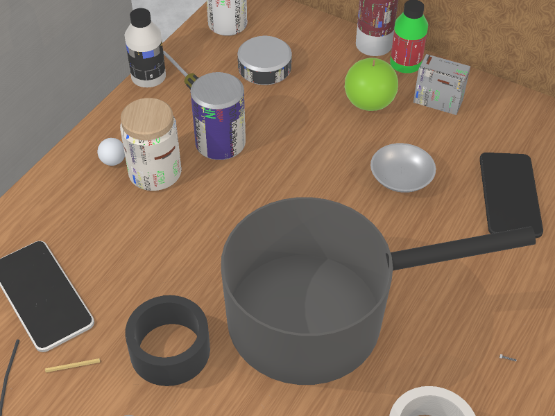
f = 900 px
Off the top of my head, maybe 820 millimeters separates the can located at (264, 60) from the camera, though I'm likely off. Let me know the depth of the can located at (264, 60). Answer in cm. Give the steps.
Actual size ≈ 8.2 cm
Endpoints: (238, 60), (291, 60)
Size in pixels = 291 − 238 = 53 px
Distance from the camera = focal length × actual size / size in pixels = 900 × 8.2 / 53 = 139.2 cm
